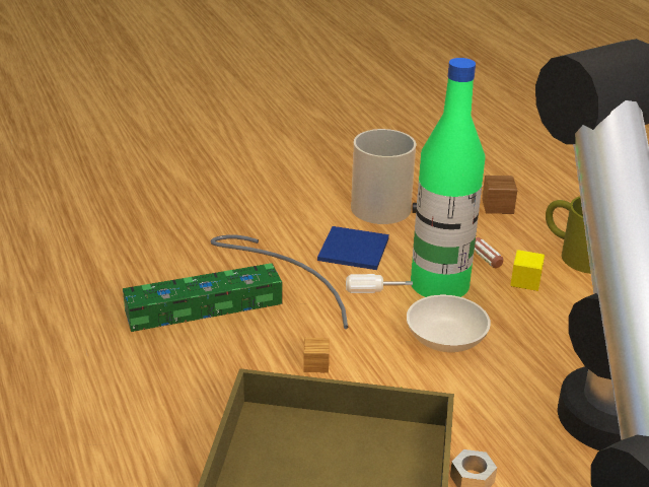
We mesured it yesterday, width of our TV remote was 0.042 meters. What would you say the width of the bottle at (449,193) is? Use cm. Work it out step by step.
Distance from the camera ≈ 116.8 cm
Edges: (418, 174), (482, 181)
Apparent size = √((482 − 418)² + (181 − 174)²) = 64 px
Focal length ≈ 990 px
Real size = distance from the camera × apparent size ÷ focal length = 116.8 × 64 ÷ 990 = 7.6 cm
